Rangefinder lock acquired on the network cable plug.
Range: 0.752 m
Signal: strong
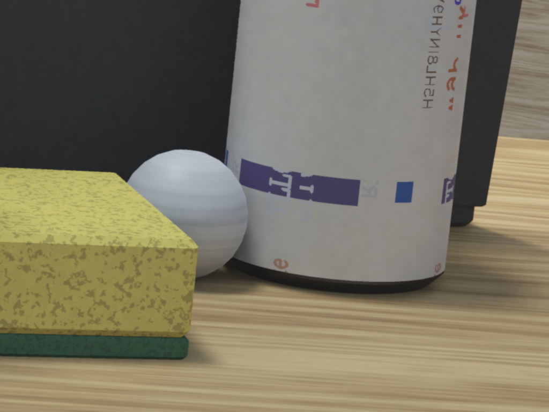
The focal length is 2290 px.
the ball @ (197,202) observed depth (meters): 0.687
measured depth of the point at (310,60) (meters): 0.695
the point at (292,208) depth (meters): 0.704
